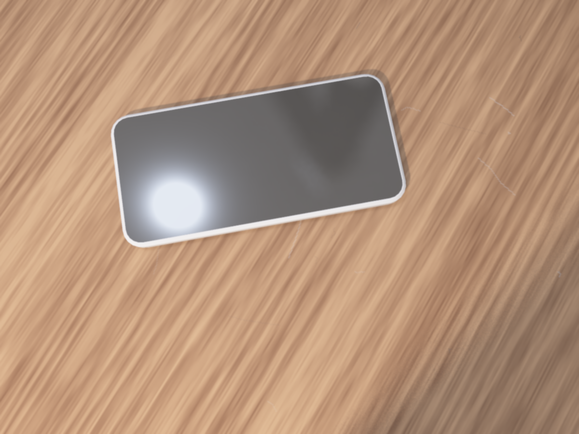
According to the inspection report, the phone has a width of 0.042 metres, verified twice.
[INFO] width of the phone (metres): 0.042
